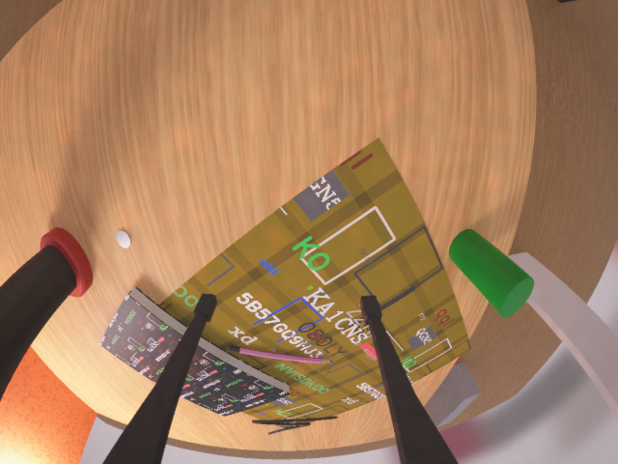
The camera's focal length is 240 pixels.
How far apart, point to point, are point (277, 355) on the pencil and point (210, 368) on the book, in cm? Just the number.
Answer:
9
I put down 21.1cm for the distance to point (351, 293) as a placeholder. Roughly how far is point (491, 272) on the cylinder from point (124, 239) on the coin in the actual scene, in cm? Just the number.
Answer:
33
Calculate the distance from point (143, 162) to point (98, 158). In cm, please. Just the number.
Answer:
5.6
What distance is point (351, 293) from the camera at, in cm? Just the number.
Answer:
22.8
